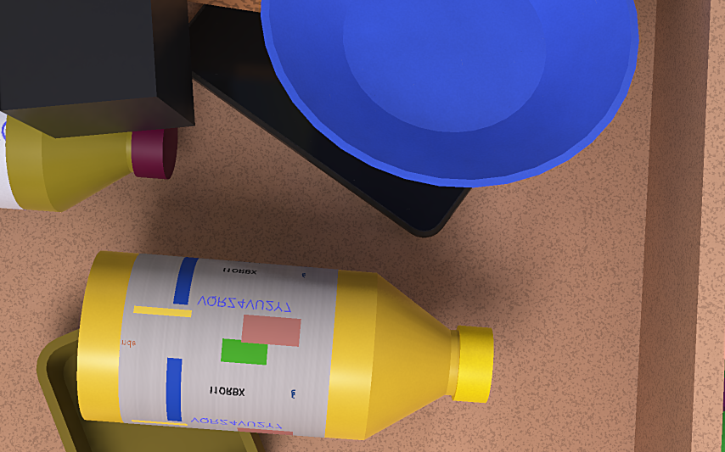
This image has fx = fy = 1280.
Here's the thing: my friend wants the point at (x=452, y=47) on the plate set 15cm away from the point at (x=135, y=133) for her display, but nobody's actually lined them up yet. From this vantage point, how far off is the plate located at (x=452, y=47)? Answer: 48.7cm
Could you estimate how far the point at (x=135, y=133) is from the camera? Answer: 53.3cm
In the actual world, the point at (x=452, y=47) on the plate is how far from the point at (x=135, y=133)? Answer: 13.8cm
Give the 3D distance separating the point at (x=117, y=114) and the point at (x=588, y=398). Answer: 23.2cm
